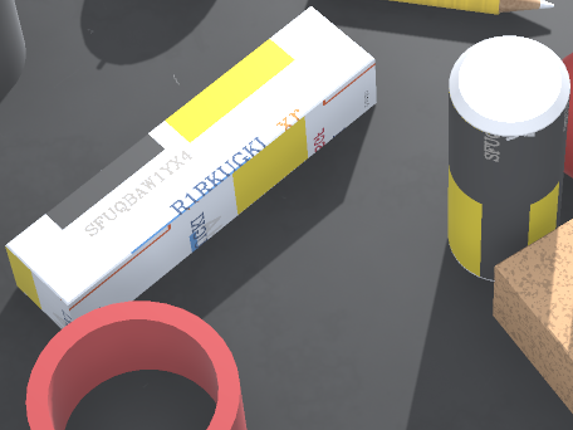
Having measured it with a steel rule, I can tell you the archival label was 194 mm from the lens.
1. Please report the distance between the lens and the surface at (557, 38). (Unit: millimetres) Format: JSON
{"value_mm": 1219}
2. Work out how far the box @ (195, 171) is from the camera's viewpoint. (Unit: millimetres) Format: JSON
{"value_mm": 1141}
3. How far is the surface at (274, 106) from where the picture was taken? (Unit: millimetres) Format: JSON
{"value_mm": 1159}
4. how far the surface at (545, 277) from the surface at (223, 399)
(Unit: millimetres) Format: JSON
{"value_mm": 157}
